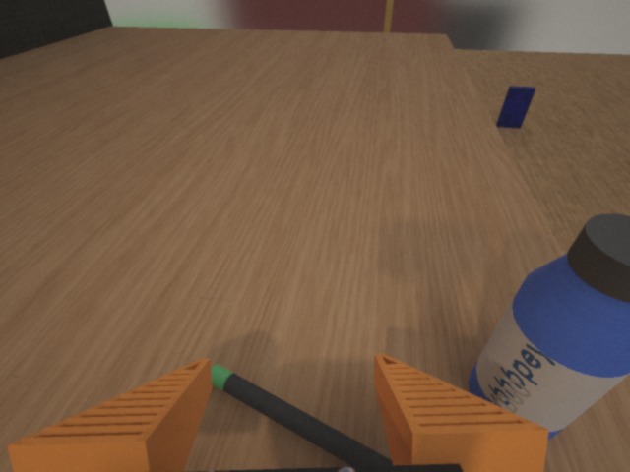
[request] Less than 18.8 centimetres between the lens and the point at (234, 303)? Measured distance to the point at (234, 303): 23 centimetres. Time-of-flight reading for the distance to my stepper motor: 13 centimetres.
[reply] no
